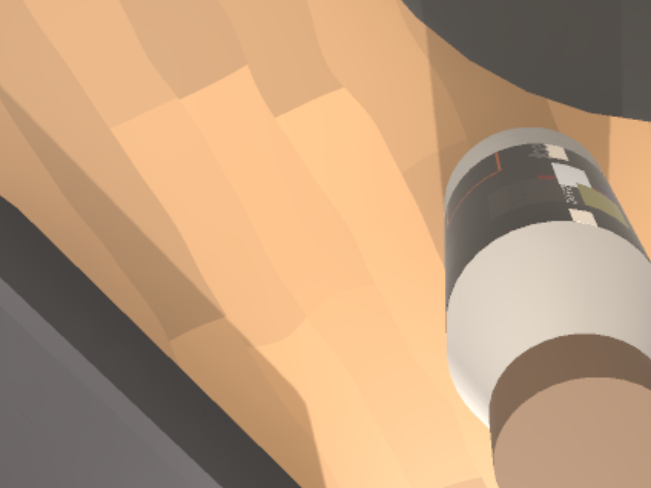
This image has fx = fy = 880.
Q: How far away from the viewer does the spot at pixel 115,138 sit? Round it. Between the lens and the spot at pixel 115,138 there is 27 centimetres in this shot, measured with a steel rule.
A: It's 27 centimetres.
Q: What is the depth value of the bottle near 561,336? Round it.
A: The camera is 16 centimetres from the bottle near 561,336.
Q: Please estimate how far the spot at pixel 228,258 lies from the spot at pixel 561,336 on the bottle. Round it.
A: 14 centimetres
